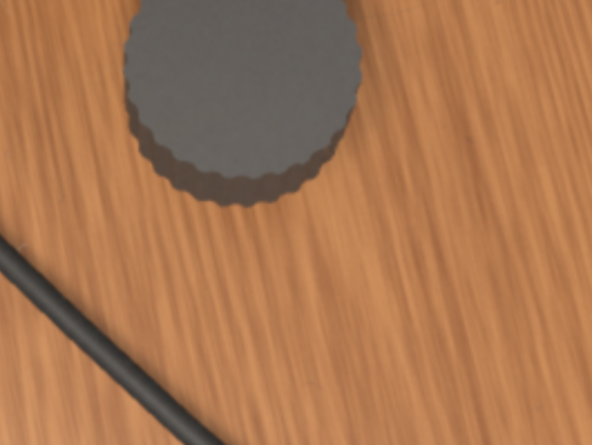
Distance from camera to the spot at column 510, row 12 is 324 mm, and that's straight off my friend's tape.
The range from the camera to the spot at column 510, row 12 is 324 mm.
